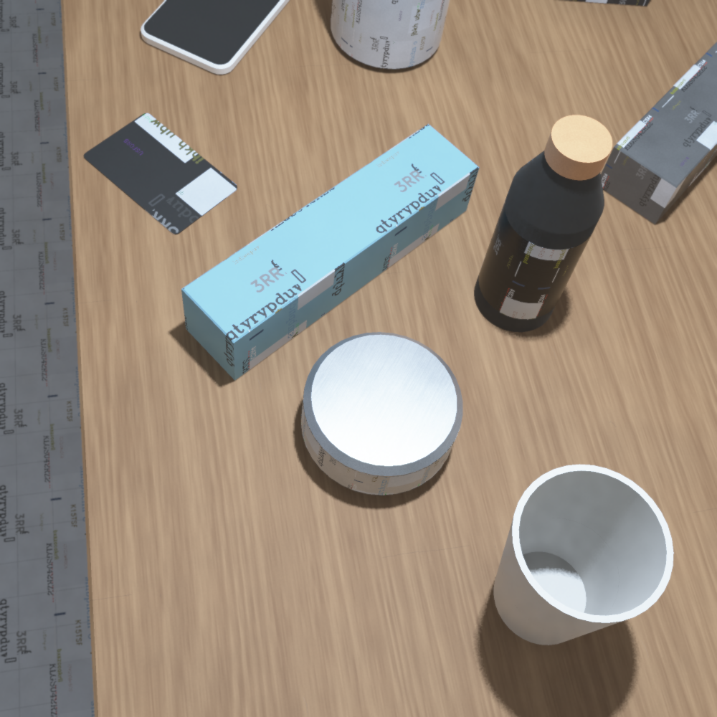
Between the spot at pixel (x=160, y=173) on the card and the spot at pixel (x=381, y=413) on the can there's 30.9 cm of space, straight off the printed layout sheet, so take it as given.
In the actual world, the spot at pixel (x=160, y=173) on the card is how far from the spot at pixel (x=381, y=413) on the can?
30.9 cm.

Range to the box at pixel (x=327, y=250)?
About 75.1 cm.

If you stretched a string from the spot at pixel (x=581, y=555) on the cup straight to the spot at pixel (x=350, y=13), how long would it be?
About 51.8 cm.

